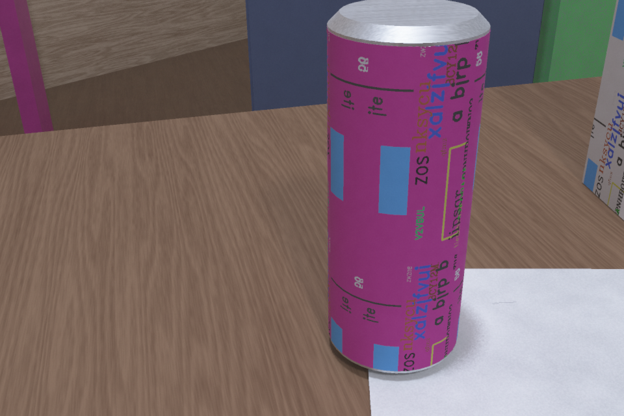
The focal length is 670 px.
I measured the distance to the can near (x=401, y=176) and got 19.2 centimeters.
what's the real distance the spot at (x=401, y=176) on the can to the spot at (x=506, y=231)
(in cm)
14.5
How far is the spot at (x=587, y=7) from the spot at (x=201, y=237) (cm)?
143.5
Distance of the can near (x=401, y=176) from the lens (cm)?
19.2
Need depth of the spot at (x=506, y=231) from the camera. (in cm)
31.9
